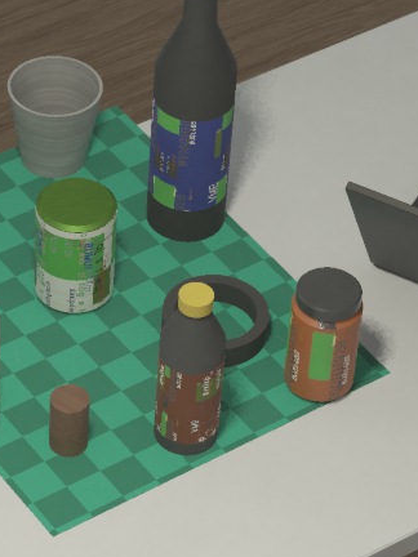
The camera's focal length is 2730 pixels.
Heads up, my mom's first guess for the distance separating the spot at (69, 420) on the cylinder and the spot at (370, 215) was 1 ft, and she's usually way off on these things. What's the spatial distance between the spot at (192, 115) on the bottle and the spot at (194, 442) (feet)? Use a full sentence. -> The 3D distance between the spot at (192, 115) on the bottle and the spot at (194, 442) comes to 1 ft.
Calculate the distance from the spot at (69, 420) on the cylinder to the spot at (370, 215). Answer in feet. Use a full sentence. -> A string stretched from the spot at (69, 420) on the cylinder to the spot at (370, 215) would measure 1.1 ft.
